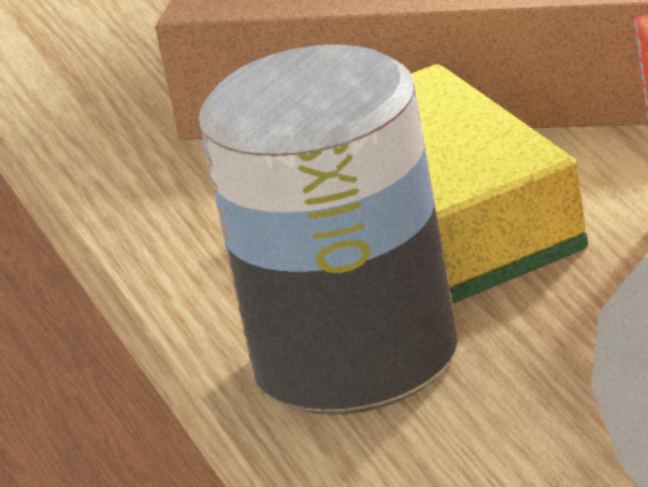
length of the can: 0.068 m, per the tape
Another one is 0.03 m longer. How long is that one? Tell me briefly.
It works out to 0.098 m.

